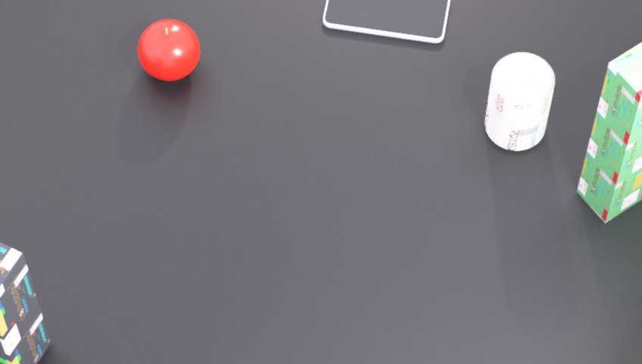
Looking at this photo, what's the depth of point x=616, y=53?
220 cm.
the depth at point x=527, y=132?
209 cm.
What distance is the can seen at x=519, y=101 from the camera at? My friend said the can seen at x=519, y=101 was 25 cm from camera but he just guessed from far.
204 cm.
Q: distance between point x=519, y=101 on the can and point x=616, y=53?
23 cm.
